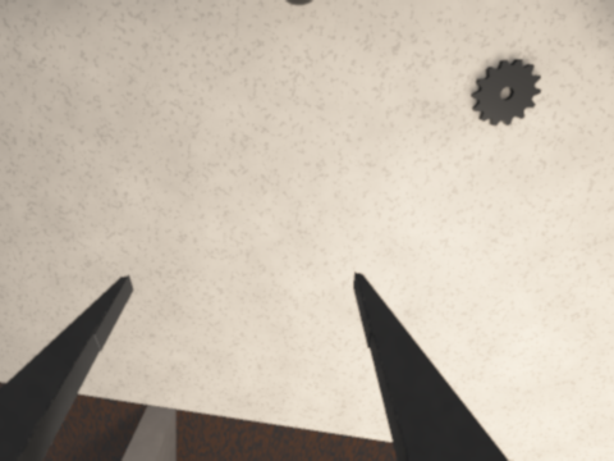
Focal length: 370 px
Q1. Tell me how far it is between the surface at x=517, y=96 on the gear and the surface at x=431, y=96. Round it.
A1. approximately 3 inches

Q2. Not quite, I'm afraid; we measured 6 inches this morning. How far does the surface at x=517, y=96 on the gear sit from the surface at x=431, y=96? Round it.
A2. 6 inches

